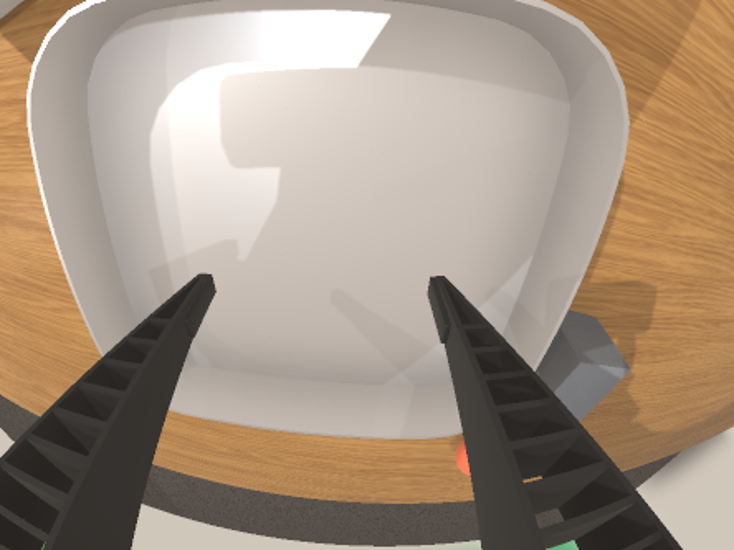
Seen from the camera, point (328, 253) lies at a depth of 16.2cm.
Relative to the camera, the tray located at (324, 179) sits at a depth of 14.1cm.
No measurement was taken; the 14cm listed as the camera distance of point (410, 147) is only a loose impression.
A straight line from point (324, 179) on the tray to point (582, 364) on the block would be 15.1cm long.
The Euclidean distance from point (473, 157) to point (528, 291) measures 7.6cm.
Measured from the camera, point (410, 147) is 13.4cm away.
